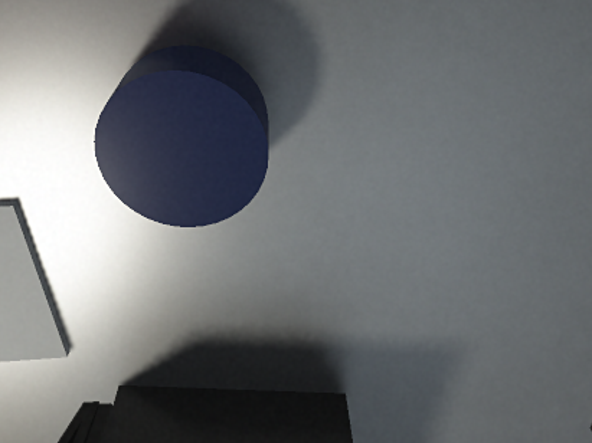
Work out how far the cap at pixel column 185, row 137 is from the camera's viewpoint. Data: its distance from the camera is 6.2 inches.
6.2 inches.
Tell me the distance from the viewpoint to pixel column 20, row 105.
6.9 inches.
